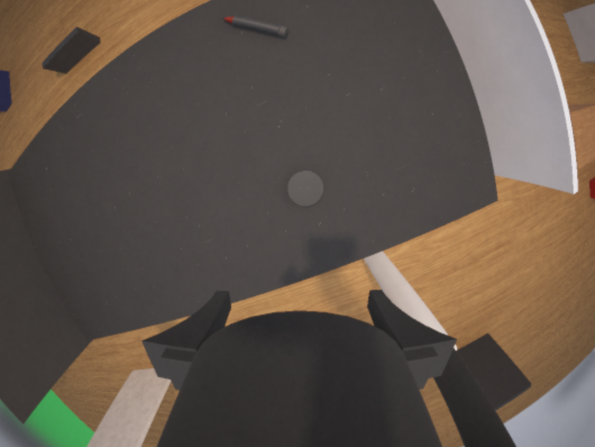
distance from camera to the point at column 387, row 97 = 14.4in
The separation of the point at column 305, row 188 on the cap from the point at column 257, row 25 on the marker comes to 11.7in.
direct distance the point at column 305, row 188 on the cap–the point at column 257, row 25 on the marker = 11.7in
